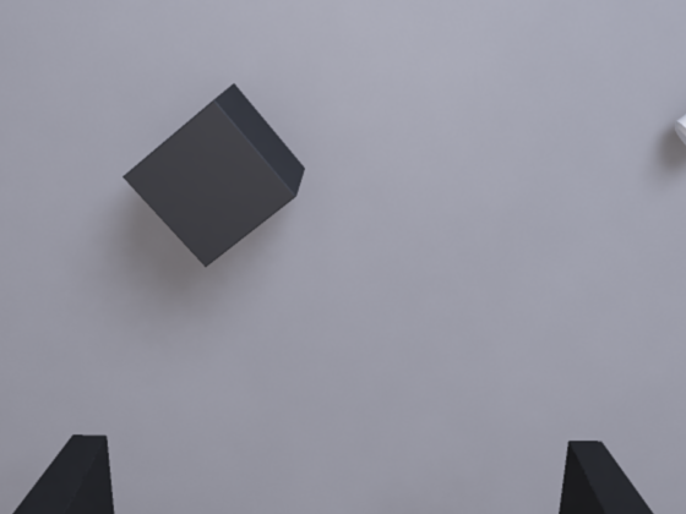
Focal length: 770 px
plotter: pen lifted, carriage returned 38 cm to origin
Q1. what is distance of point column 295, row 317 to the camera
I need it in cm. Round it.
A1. 20 cm

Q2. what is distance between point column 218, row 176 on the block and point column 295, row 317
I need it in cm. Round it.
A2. 5 cm

